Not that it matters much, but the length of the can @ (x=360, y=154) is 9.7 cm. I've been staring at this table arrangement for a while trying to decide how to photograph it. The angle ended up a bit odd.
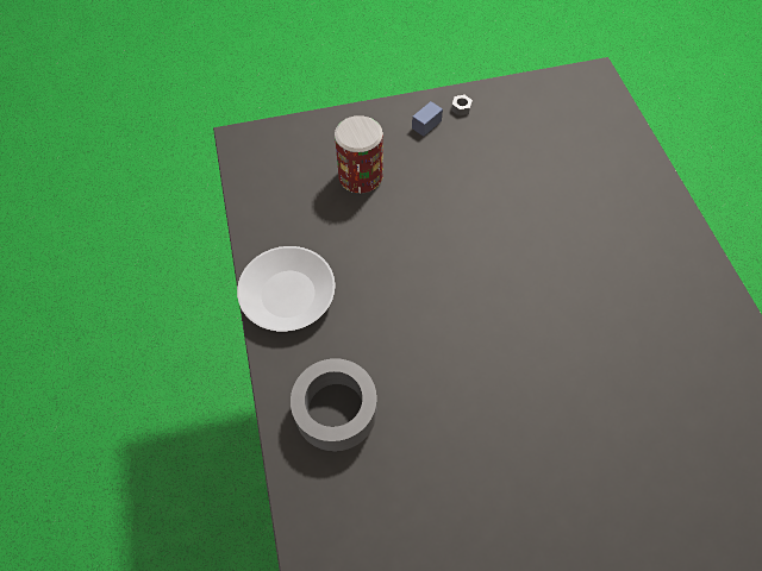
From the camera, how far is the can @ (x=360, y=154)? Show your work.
Real size = 9.7 cm (your figure)
Opposite edges: (357, 115), (360, 193)
Apparent size = sqrt((360 - 357)^2 + (193 - 115)^2) = 78 px
Focal length: about 640 px
Distance from the camera = focal length * real size / apparent size = 640 * 9.7 / 78 = 79.6 cm
